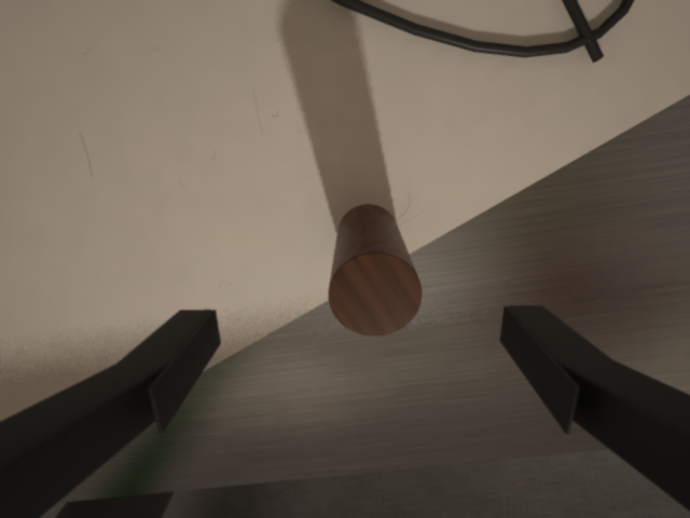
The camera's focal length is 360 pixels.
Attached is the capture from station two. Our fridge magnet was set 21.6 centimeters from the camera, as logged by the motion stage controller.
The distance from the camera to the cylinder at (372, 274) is 12.4 centimeters.
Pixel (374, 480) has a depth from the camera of 46.9 centimeters.
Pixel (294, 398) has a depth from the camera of 23.9 centimeters.
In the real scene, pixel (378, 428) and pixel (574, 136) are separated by 20.9 centimeters, point to point.
